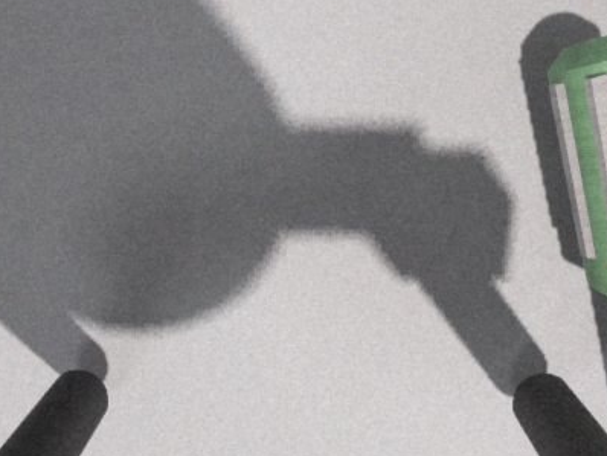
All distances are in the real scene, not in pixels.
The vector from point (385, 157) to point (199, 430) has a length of 76 millimetres.
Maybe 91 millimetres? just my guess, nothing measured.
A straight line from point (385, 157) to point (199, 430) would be 76 millimetres long.
